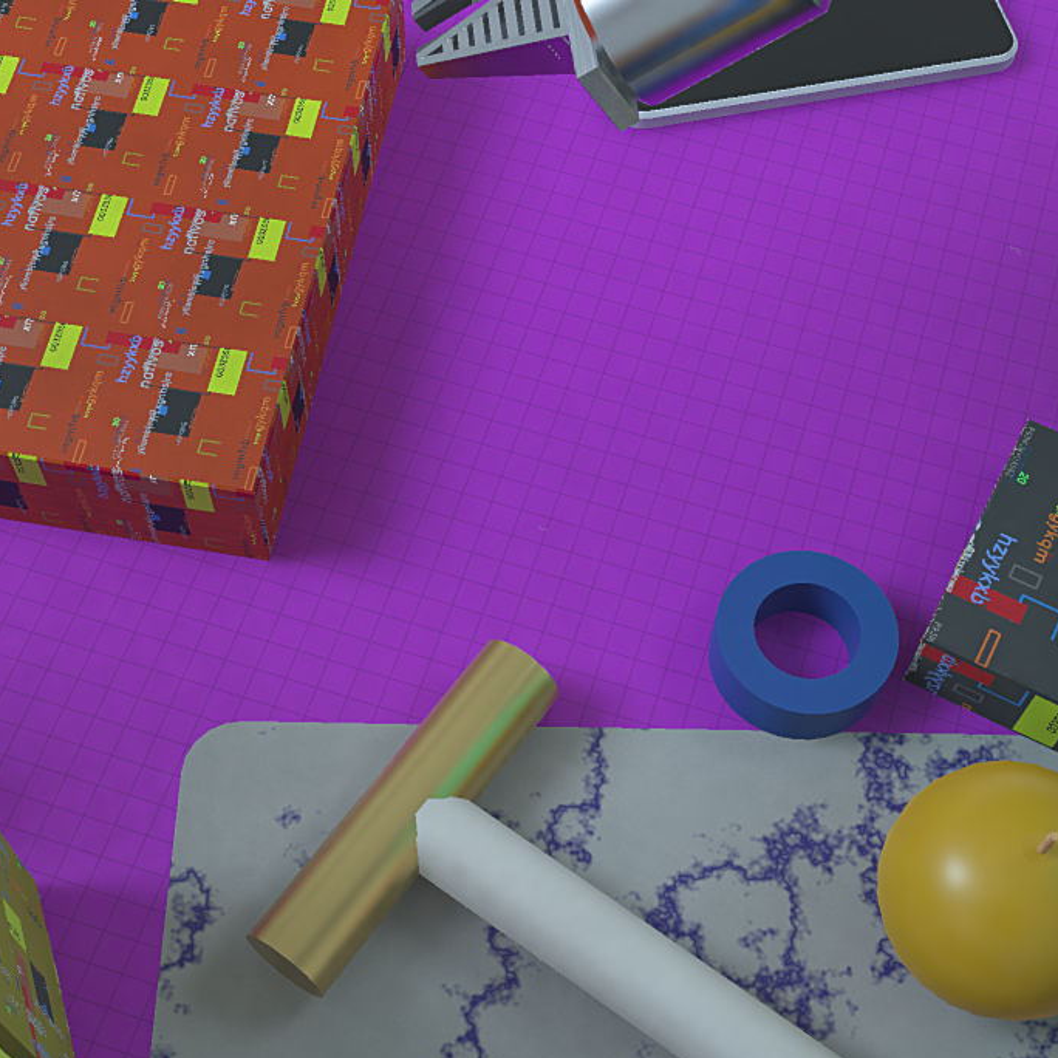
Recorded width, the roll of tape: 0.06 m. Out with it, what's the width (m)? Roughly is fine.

0.06 m

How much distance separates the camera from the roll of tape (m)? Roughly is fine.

0.59 m

